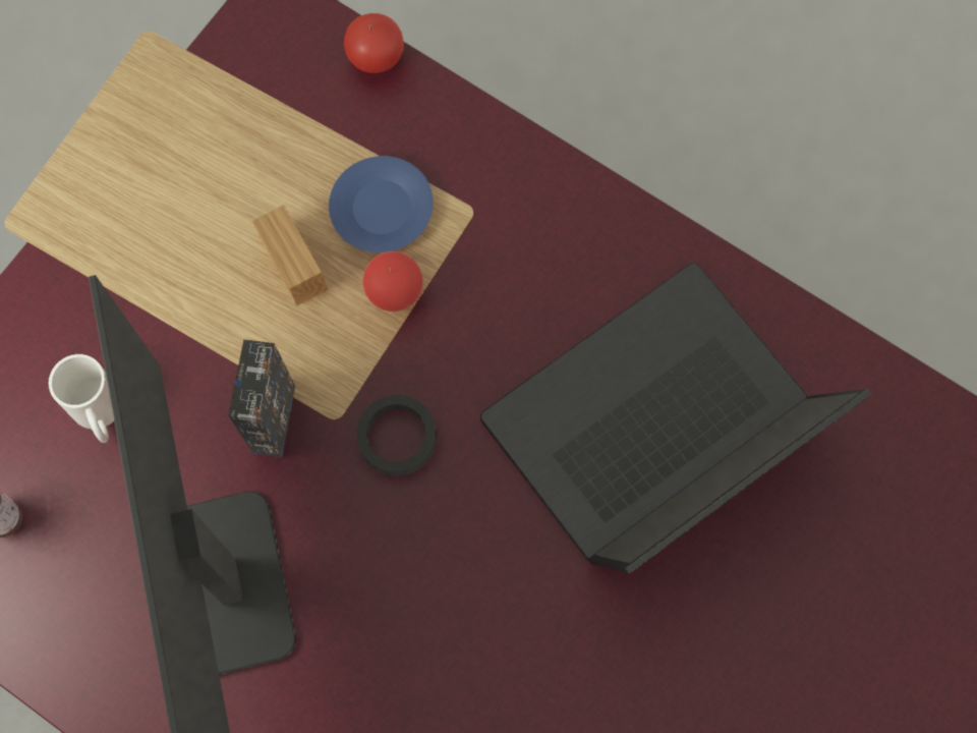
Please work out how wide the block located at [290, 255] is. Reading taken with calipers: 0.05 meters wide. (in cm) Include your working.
Real span = 5.0 cm (given)
Answer: 5.0 cm
